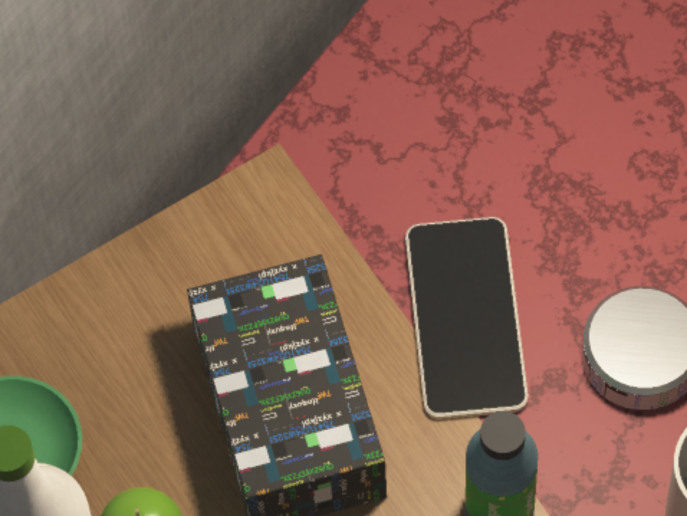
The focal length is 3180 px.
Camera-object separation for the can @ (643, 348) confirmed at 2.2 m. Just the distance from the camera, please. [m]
2.2
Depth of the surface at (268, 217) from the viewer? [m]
2.29
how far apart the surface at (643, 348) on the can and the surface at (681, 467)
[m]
0.09
